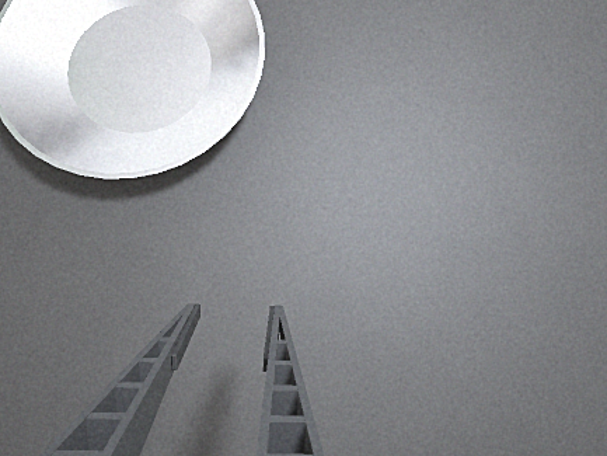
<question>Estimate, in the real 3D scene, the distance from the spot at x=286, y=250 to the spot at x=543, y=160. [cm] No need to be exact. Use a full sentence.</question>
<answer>The segment joining the spot at x=286, y=250 and the spot at x=543, y=160 has a length of 16 cm.</answer>
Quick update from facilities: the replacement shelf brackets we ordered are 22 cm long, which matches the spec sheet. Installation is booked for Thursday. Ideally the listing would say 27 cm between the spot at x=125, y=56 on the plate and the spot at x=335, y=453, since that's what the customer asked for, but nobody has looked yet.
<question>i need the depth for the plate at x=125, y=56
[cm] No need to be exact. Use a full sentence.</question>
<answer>The range from the camera to the plate at x=125, y=56 is 26 cm.</answer>
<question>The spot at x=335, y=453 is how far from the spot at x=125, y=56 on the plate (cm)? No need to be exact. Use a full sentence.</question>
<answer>Measured in 3D, the distance from the spot at x=125, y=56 on the plate to the spot at x=335, y=453 is 25 cm.</answer>
